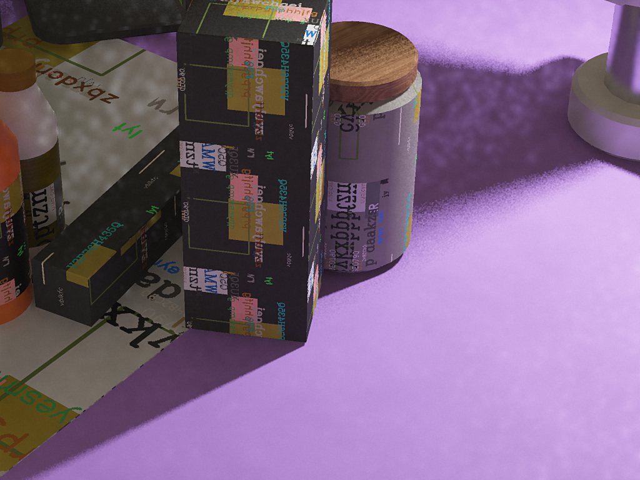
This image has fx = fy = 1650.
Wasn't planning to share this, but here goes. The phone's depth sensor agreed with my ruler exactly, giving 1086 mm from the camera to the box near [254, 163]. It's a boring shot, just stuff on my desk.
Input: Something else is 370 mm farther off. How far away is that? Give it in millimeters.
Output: 1456 mm.
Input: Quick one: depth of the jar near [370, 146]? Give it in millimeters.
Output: 1164 mm.
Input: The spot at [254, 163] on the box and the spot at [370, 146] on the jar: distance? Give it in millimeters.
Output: 112 mm.
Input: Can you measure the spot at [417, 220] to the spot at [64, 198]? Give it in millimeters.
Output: 280 mm.
